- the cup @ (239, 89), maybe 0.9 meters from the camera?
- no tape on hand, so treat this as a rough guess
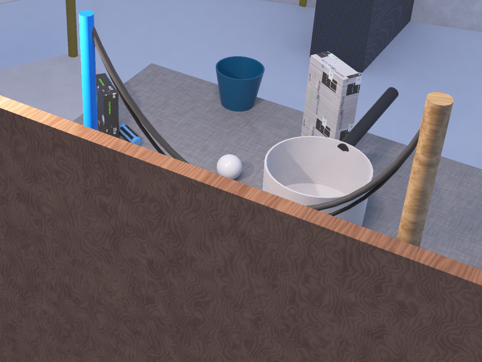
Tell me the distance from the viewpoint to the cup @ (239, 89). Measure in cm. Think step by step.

Actual span ≈ 10.9 cm
Endpoints: (240, 56), (240, 111)
Span in pixels = 111 − 56 = 55 px
Focal length ≈ 920 px
Depth = focal length × actual span / span in pixels = 920 × 10.9 / 55 = 182.3 cm
